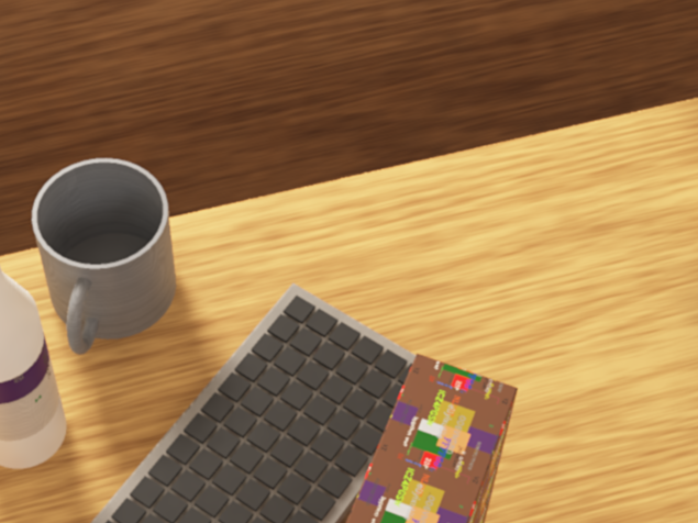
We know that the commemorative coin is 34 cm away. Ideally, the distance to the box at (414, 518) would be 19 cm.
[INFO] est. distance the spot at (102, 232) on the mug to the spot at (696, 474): 44.6 cm.
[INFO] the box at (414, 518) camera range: 79.2 cm.
